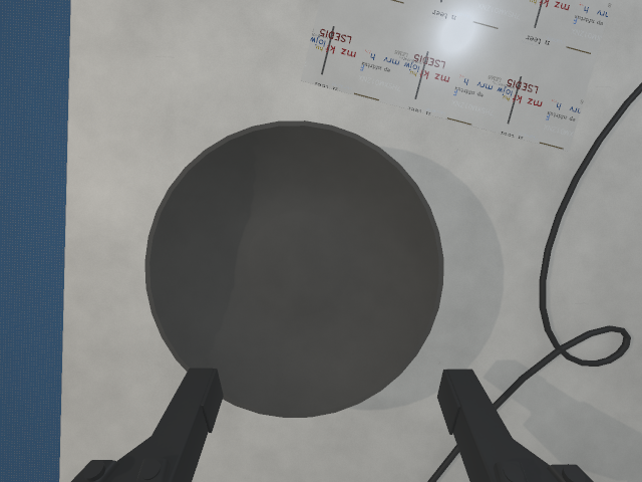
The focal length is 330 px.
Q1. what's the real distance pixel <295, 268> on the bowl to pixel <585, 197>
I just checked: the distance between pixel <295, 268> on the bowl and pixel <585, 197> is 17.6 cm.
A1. I'll go with the given 17.6 cm.

